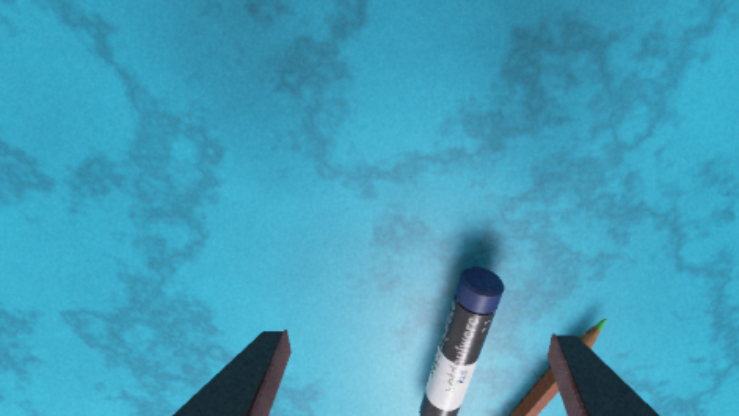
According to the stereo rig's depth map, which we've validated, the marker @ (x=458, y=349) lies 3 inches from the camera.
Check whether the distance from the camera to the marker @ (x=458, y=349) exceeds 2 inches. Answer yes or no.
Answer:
Yes.
